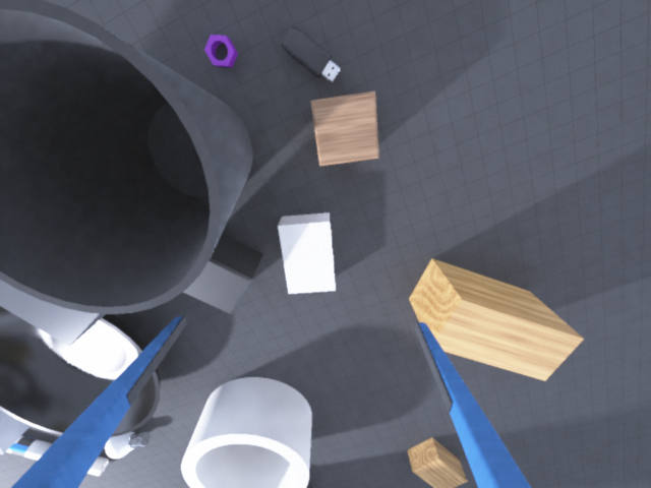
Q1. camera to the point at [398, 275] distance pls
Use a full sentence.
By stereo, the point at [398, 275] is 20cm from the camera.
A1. Seen from the camera, the point at [398, 275] lies at a depth of 20cm.

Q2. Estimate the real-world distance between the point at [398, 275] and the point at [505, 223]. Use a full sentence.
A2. In the real scene, the point at [398, 275] and the point at [505, 223] are separated by 7.4cm, point to point.

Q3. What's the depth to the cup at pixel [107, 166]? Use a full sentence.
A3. The cup at pixel [107, 166] has a depth from the camera of 13.7cm.

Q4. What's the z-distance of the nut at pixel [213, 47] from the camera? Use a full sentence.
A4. Along the camera's viewing axis, the nut at pixel [213, 47] is 14.3cm out.

